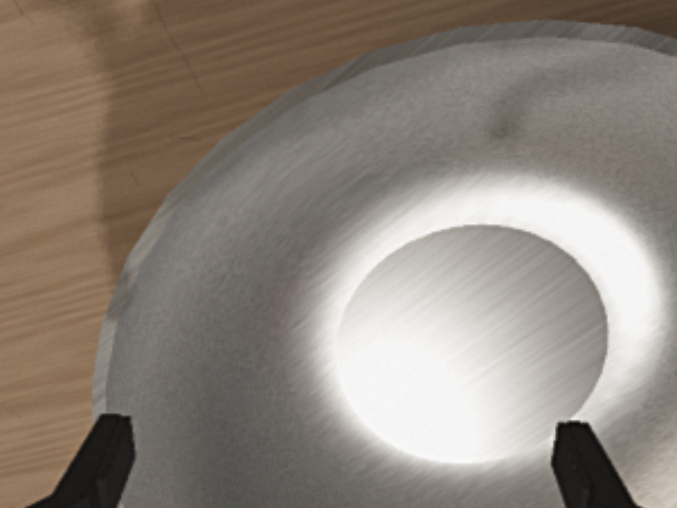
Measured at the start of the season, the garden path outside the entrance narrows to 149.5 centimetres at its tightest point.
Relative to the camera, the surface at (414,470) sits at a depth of 23.8 centimetres.
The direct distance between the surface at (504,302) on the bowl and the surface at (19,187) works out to 13.1 centimetres.
